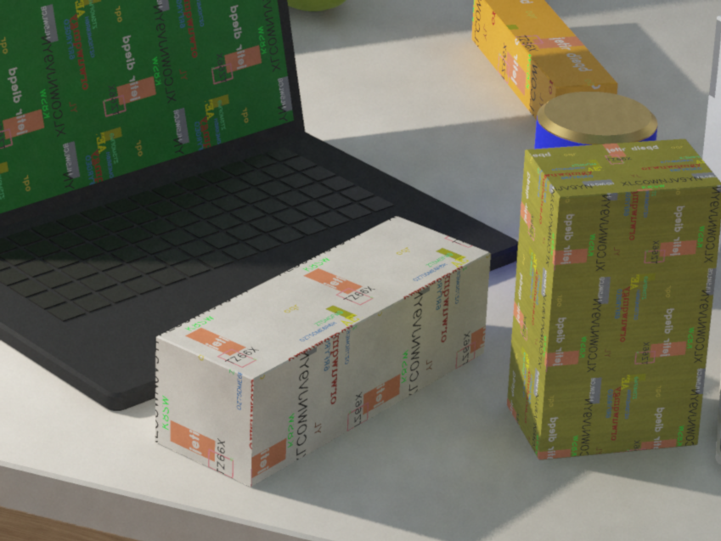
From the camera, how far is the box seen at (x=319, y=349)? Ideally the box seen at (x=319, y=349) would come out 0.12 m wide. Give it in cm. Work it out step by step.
Actual size ≈ 9.6 cm
Opposite edges: (285, 272), (361, 423)
Size in pixels = √((361 − 285)² + (423 − 272)²) = 169 px
Focal length ≈ 2960 px
Distance from the camera = focal length × actual size / size in pixels = 2960 × 9.6 / 169 = 168.1 cm
